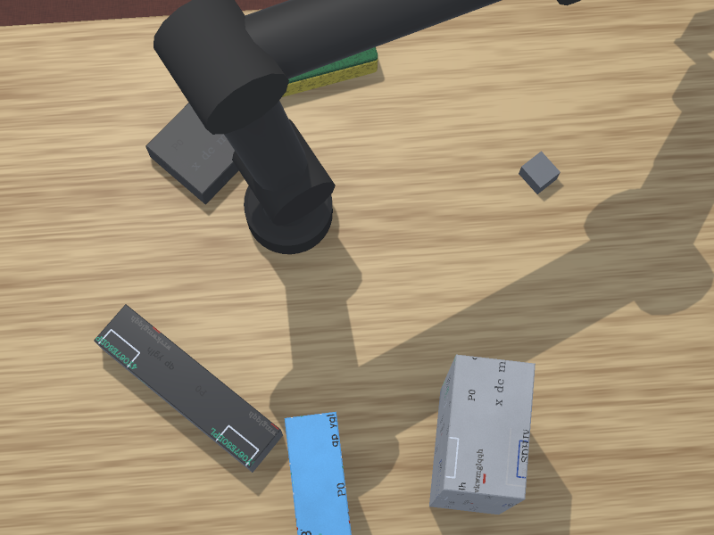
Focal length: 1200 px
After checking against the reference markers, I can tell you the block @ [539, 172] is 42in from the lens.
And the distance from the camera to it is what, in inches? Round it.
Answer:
42
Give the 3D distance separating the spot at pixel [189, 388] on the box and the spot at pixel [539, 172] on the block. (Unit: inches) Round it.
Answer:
14
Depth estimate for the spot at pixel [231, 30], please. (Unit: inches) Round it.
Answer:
28
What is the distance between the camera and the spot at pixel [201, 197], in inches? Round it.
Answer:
42
